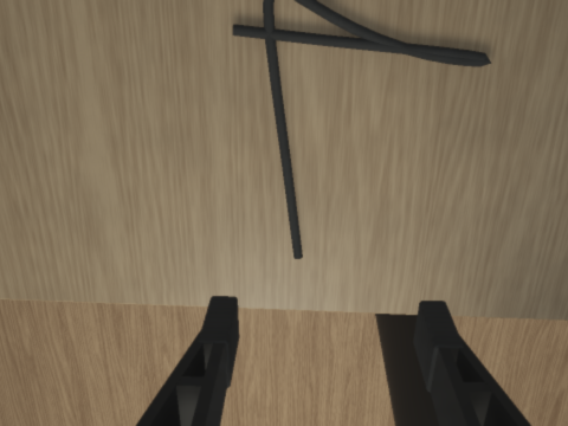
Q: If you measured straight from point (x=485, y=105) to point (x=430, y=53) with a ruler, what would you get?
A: The distance from point (x=485, y=105) to point (x=430, y=53) is 5.4 cm.
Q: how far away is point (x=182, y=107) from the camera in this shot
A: The camera is separated from point (x=182, y=107) by 34.3 cm.
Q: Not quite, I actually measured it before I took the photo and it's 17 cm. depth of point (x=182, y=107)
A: Seen from the camera, point (x=182, y=107) lies at a depth of 17 cm.
